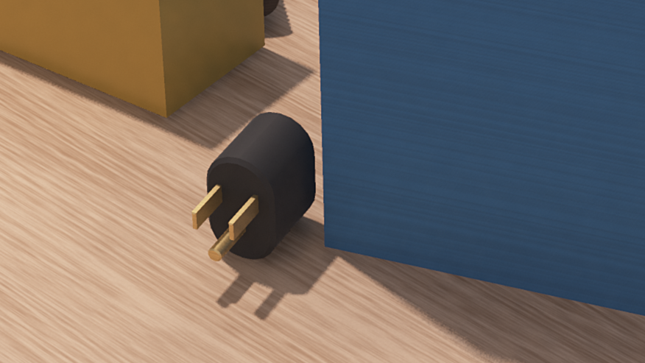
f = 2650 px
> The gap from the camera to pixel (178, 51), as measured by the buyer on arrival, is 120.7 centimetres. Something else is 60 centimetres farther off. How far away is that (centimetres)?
180.7 centimetres
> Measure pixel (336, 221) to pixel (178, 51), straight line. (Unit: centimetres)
Around 13.2 centimetres
